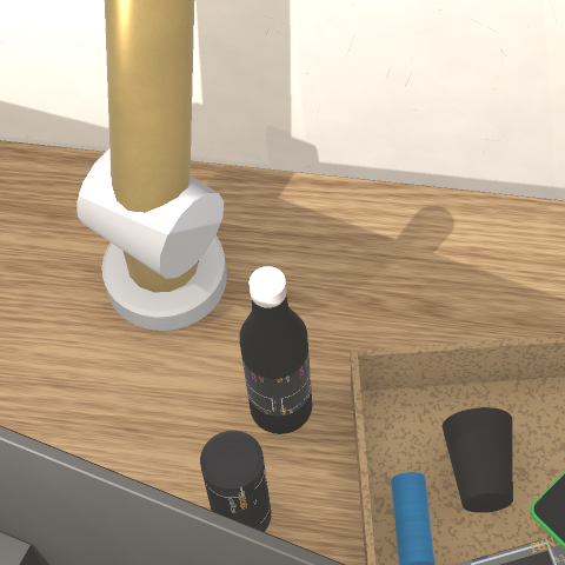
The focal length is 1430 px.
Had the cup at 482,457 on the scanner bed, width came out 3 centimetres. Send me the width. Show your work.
True span ≈ 3.0 cm (given)
Answer: 3.0 cm
